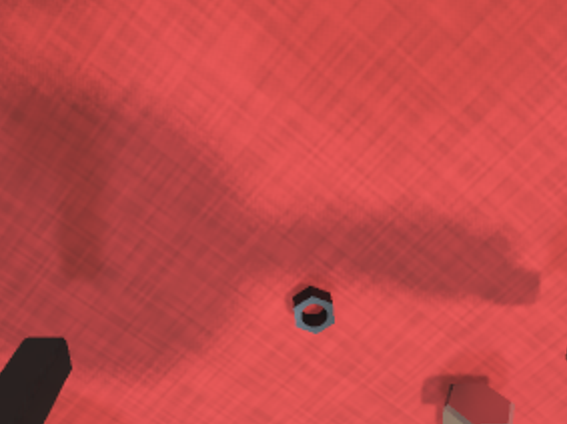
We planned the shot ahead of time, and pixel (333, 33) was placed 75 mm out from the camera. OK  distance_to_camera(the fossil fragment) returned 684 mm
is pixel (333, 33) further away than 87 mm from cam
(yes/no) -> No.
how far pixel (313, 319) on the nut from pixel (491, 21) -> Straight line: 62 mm.
